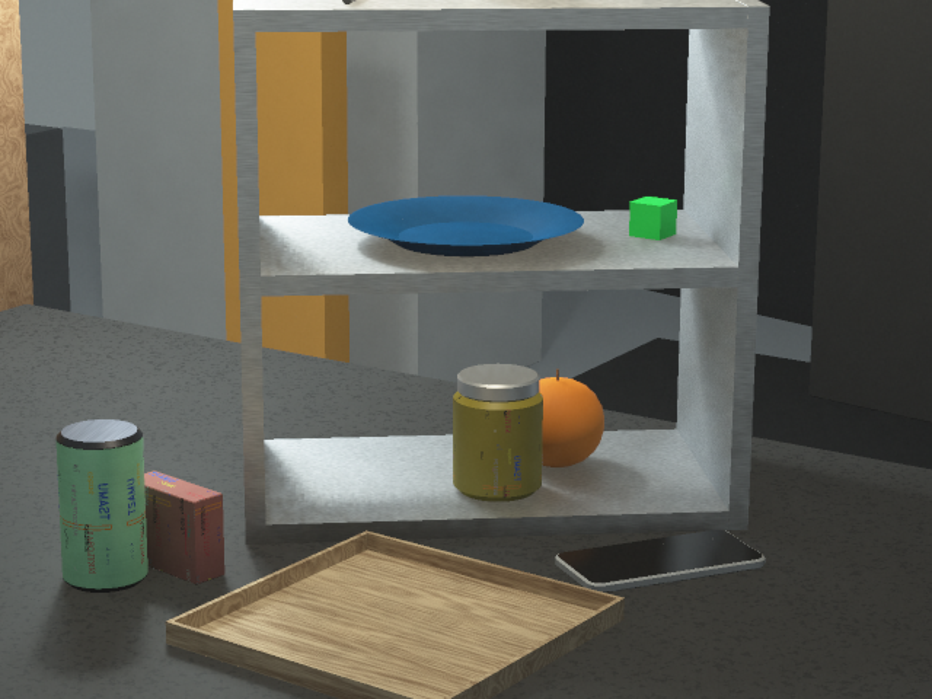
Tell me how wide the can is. 0.06 m
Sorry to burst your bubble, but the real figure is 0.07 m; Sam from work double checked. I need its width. 0.07 m
